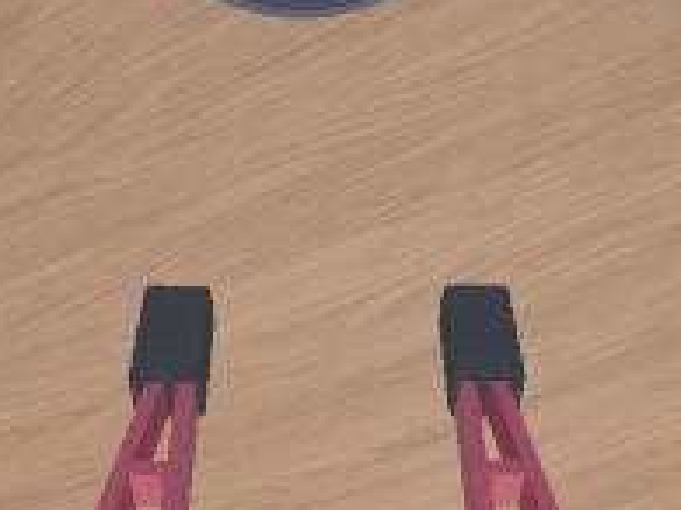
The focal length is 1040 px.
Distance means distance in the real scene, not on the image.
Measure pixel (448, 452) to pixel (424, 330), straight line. Roughly 2.9 in in a straight line.
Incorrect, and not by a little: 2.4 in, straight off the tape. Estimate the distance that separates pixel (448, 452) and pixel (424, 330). 2.4 in
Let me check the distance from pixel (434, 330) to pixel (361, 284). 1.4 in
